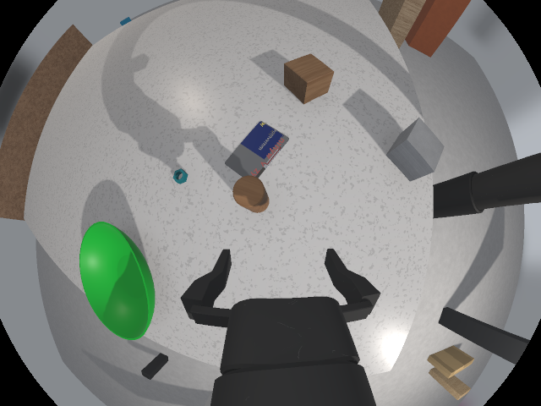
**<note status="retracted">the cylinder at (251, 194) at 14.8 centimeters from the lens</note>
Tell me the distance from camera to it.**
Approx. 17.2 centimeters

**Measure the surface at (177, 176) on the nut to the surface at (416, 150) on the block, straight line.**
Approx. 34.1 centimeters

